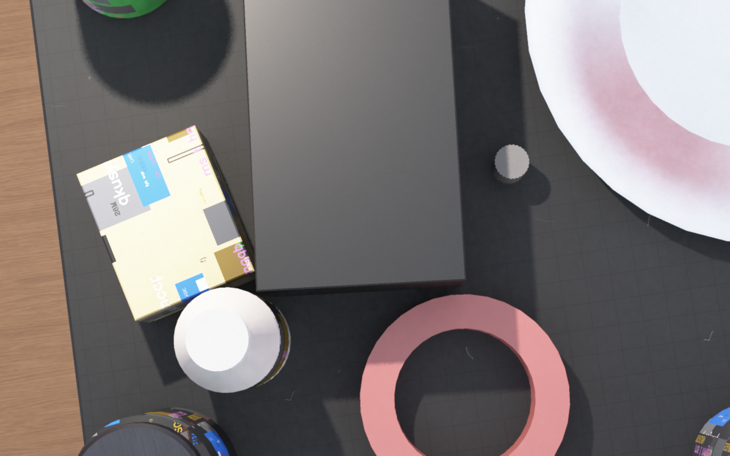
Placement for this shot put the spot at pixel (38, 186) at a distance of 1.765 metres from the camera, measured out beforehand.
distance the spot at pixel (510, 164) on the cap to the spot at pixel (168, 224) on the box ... 0.211 metres.
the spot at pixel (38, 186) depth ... 1.765 metres.
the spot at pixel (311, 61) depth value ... 0.8 metres.
